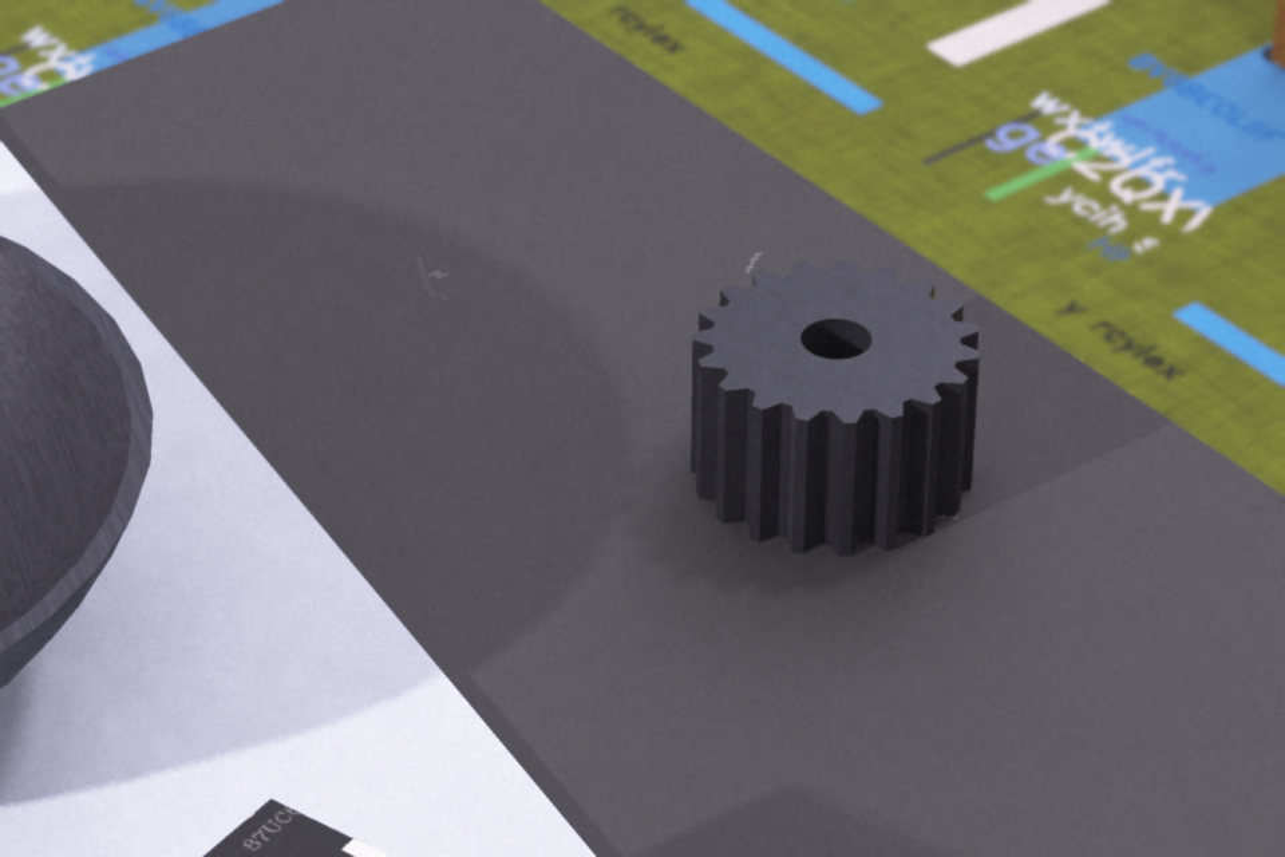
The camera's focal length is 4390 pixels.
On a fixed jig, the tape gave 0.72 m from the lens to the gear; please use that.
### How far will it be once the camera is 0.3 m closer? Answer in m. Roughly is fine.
0.42 m

